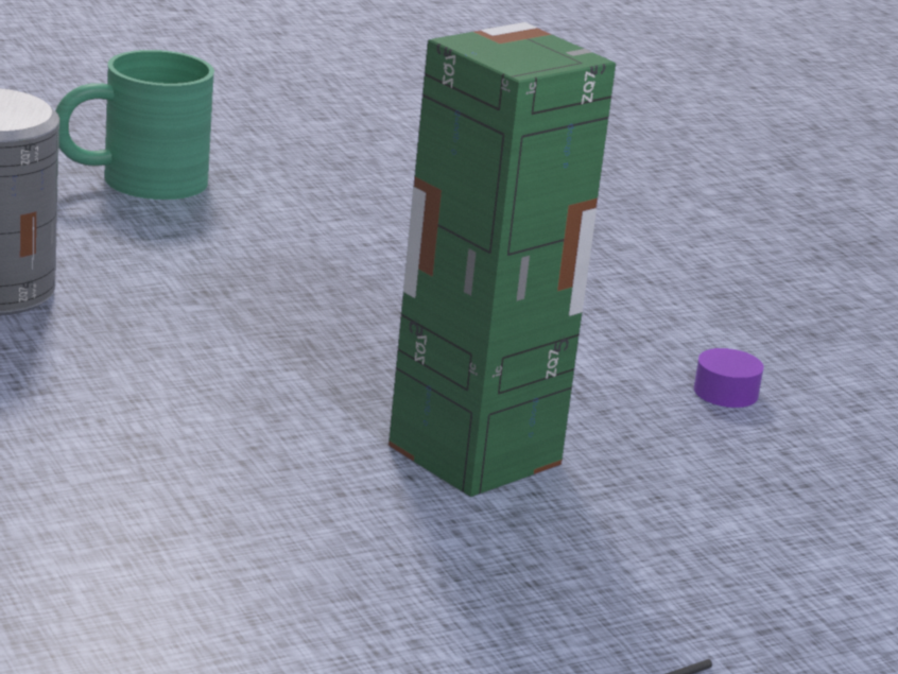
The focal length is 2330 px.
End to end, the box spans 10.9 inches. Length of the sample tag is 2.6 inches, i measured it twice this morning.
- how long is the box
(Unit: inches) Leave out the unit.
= 10.9
